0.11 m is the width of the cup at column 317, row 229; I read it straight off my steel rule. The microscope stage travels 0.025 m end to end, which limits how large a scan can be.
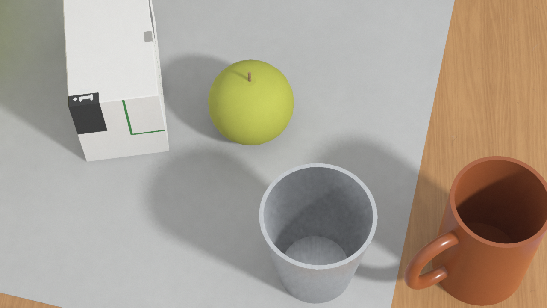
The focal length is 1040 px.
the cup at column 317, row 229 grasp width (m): 0.11
